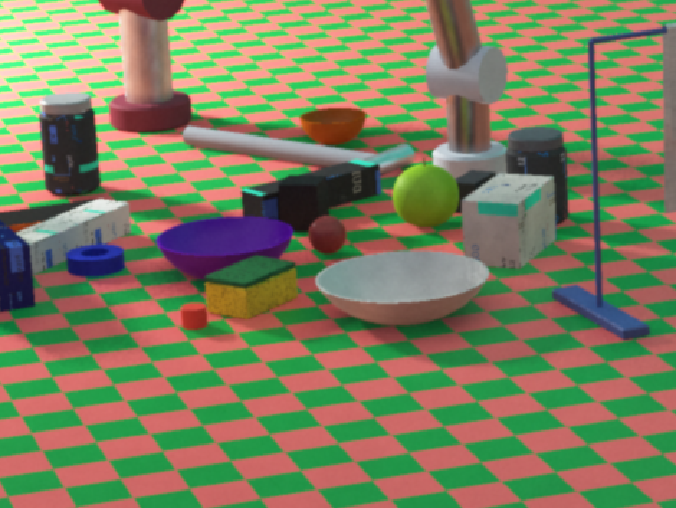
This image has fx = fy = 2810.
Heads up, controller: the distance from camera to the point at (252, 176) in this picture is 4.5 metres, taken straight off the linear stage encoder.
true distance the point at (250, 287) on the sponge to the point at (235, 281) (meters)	0.02
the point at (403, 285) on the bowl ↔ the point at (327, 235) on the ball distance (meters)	0.22
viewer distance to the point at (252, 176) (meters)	4.5
